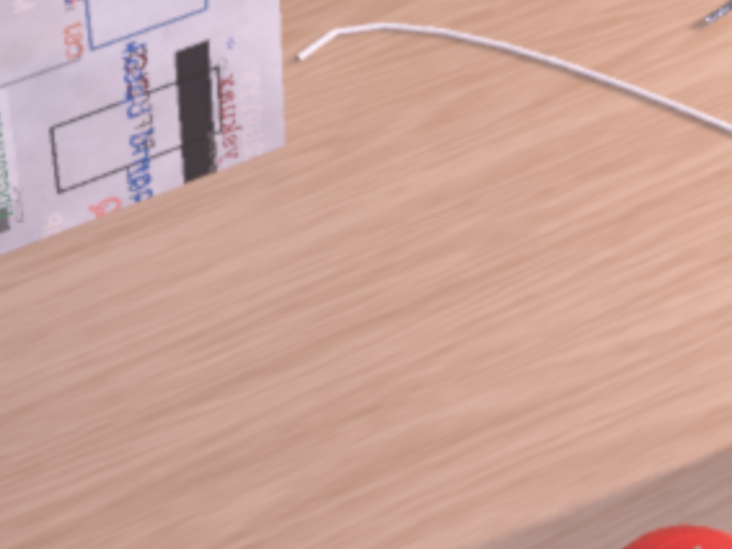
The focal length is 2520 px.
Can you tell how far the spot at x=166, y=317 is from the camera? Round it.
Approximately 113 cm.

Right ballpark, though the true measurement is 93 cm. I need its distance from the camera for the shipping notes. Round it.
Using the given value, 93 cm.

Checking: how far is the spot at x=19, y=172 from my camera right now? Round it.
It's 93 cm away.

